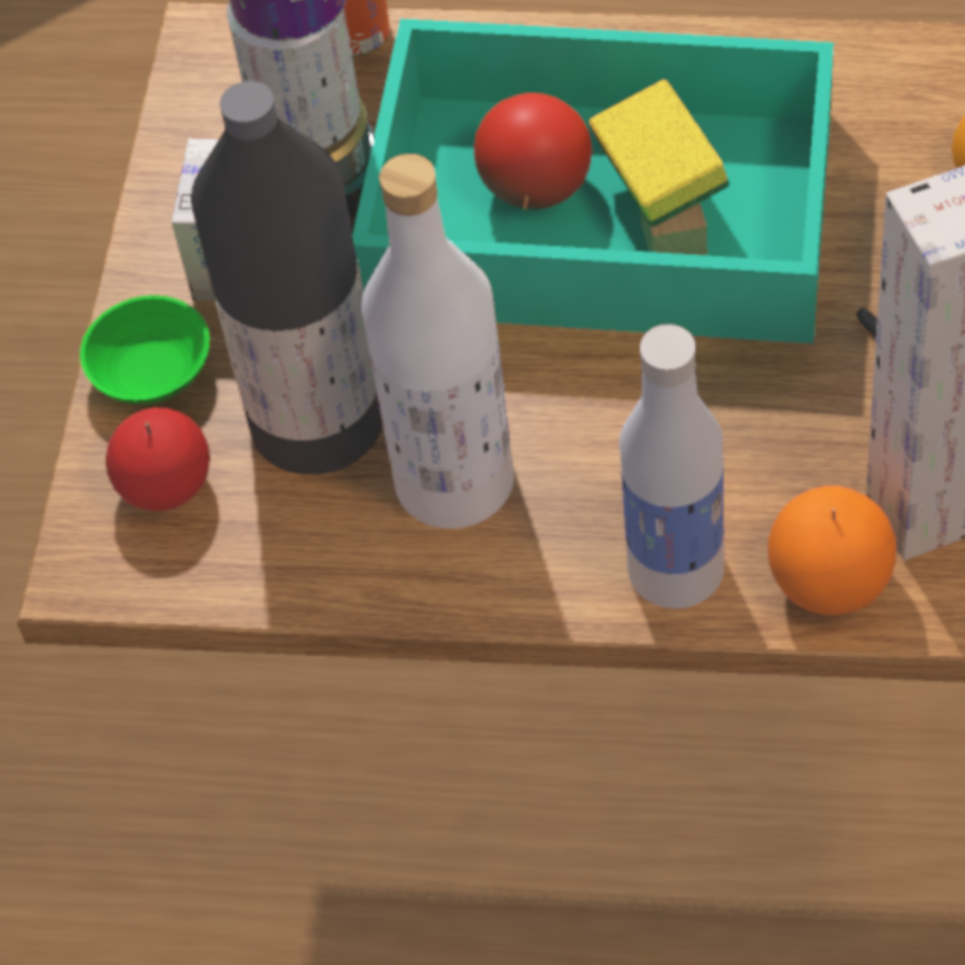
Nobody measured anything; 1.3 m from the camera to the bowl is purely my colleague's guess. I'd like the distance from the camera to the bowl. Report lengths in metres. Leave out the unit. 1.73
